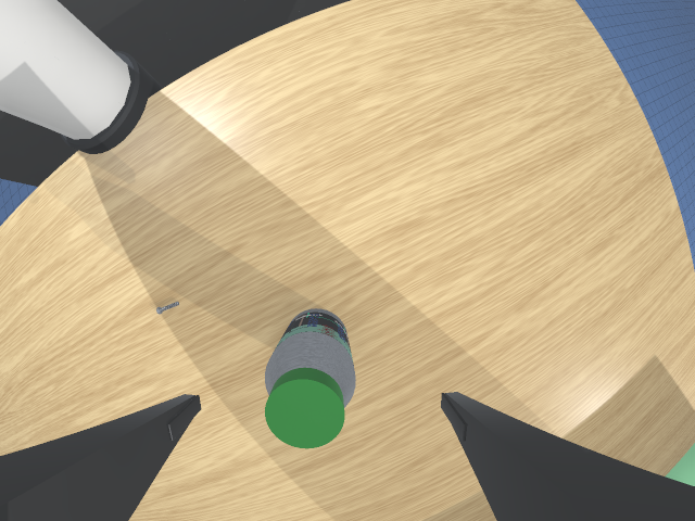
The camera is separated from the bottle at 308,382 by 12 centimeters.
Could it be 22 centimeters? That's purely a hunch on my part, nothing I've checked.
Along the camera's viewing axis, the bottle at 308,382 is 12 centimeters out.
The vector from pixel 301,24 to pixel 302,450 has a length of 34 centimeters.
